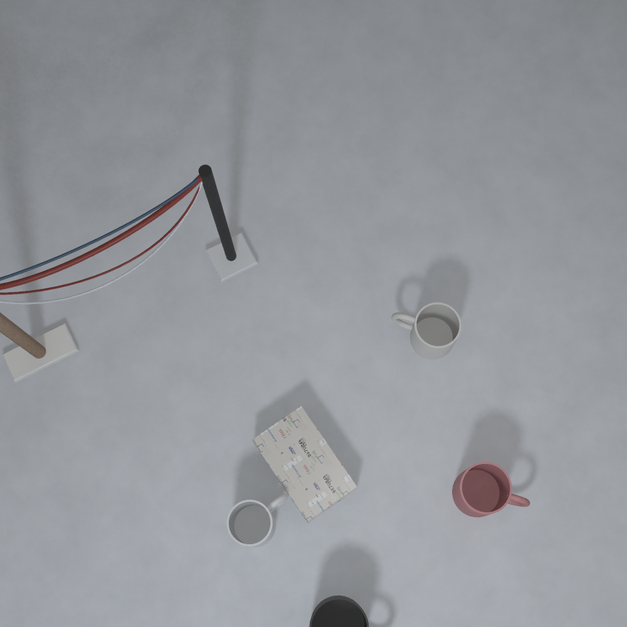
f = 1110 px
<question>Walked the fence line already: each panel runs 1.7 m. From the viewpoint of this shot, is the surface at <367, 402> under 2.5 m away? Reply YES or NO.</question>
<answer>YES</answer>
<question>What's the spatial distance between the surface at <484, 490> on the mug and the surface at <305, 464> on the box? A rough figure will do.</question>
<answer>Approximately 0.3 m.</answer>
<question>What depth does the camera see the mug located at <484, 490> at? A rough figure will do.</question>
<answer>Maybe 1.7 m.</answer>
